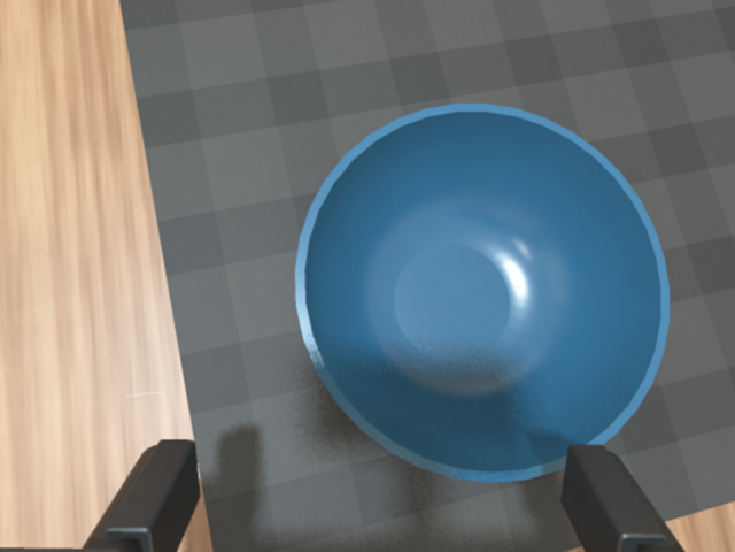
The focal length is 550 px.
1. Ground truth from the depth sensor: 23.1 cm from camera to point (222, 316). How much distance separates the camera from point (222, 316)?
23.1 cm
